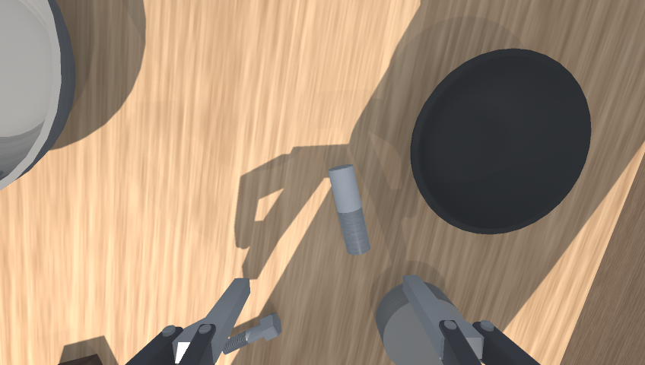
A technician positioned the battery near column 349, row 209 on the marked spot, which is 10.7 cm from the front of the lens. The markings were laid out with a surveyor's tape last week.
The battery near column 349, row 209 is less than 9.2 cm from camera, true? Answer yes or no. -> no
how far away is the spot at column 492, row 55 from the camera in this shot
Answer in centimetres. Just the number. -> 8.8
